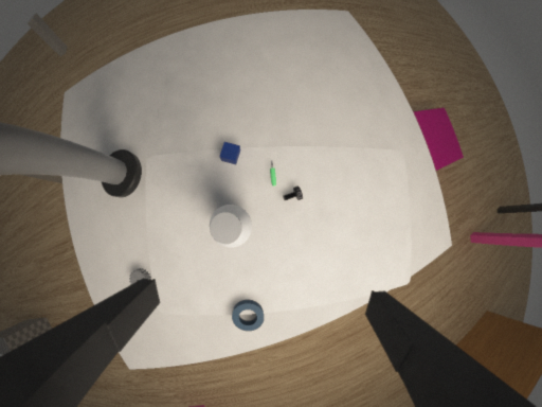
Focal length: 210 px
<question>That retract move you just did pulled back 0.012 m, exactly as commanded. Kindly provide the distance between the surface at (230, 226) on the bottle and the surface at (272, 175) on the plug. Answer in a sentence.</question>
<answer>As the crow flies, the surface at (230, 226) on the bottle to the surface at (272, 175) on the plug is 0.179 m.</answer>
